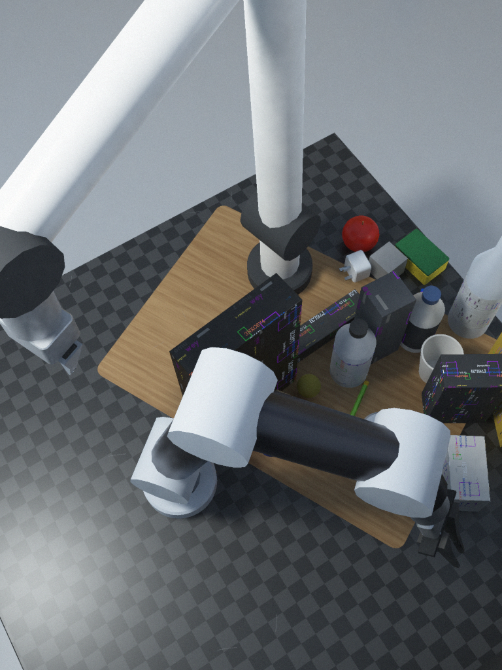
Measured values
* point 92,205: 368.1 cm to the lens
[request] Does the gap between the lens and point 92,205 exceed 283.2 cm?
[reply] Yep
